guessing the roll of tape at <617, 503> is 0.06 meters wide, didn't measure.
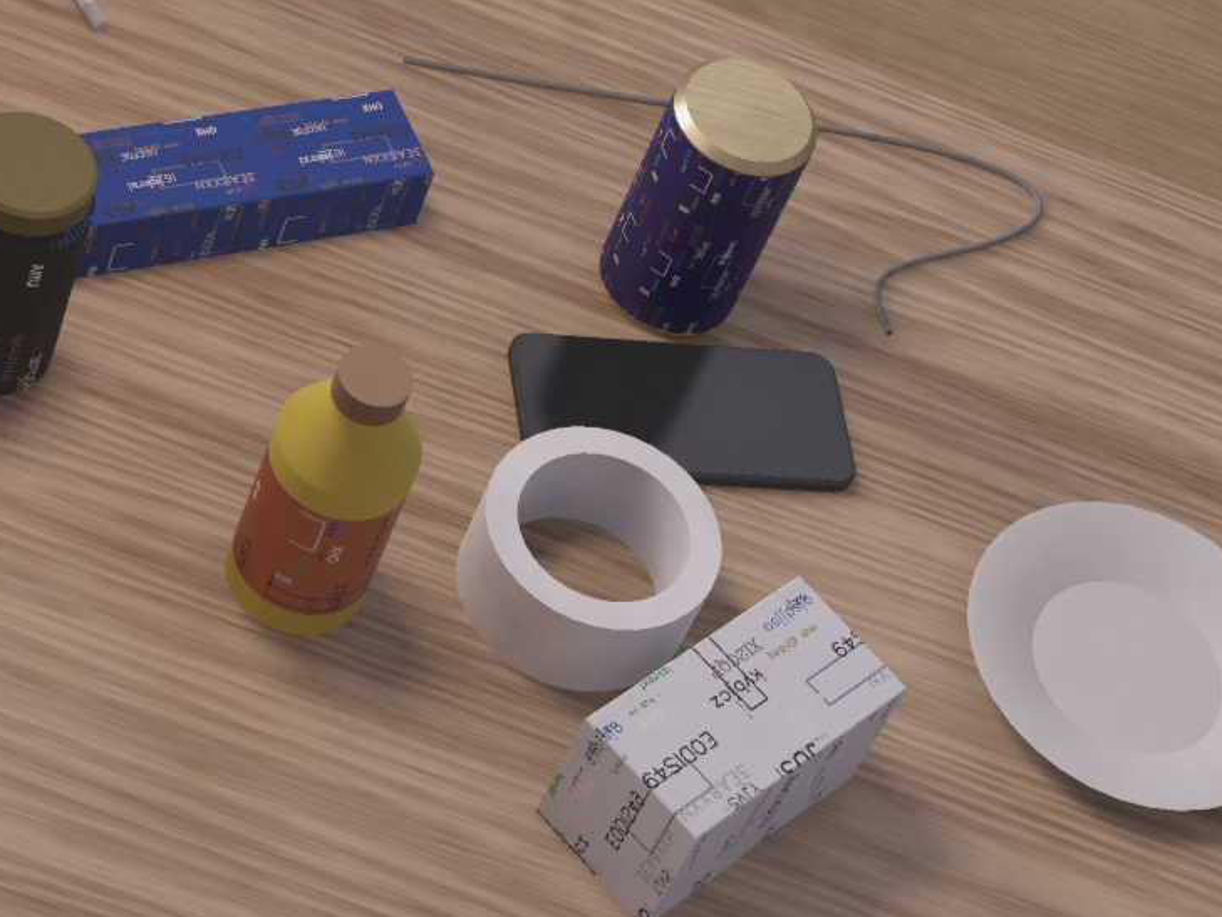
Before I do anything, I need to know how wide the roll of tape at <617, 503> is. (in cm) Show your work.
Depth ≈ 159.1 cm
Endpoints: (479, 505), (696, 614)
Apparent size = √((696 − 479)² + (614 − 505)²) = 243 px
Focal length ≈ 3830 px
True size = depth × apparent size / focal length = 159.1 × 243 / 3830 = 10.1 cm
